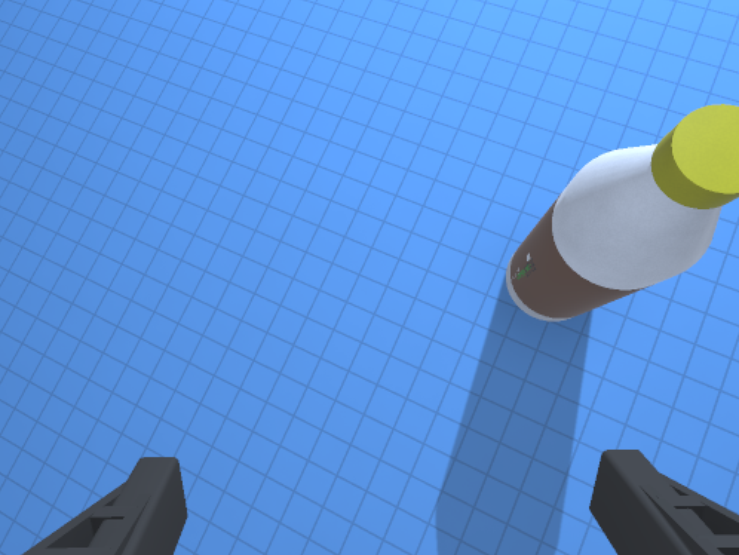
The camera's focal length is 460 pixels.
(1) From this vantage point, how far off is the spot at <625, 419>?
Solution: 30.4 cm
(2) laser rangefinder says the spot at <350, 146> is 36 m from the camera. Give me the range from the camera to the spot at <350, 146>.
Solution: About 36.4 cm, going by the photo. Is 36 m a typo?
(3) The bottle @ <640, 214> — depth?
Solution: 17.5 cm
